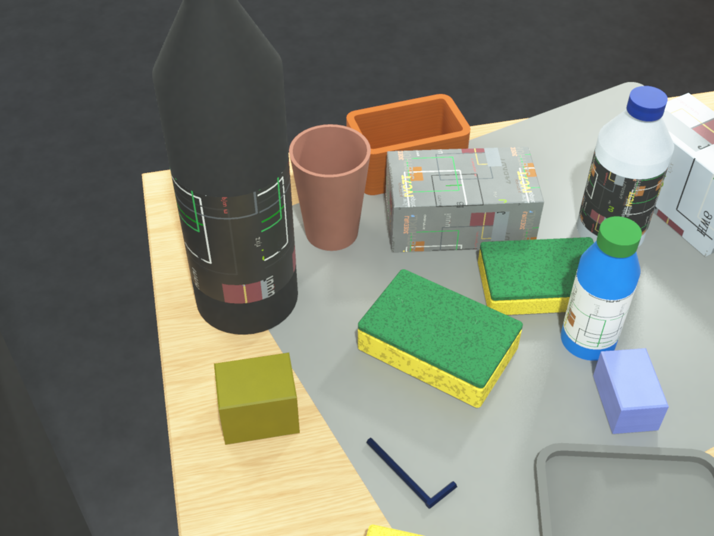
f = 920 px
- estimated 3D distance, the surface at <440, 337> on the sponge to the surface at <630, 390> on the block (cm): 15
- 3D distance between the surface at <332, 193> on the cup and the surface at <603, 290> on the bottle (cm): 23
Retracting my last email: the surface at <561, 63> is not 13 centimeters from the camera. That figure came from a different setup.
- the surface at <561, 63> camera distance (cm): 241
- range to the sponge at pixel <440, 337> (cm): 72
